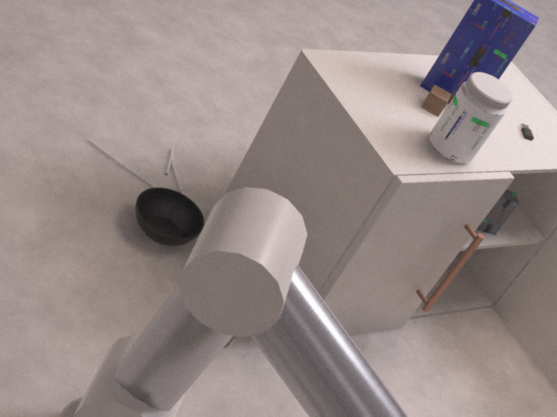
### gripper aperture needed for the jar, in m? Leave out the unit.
0.07

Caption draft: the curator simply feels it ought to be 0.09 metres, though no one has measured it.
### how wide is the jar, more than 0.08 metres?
no

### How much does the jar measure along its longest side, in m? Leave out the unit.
0.13

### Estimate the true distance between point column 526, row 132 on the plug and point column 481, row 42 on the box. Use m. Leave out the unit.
0.17

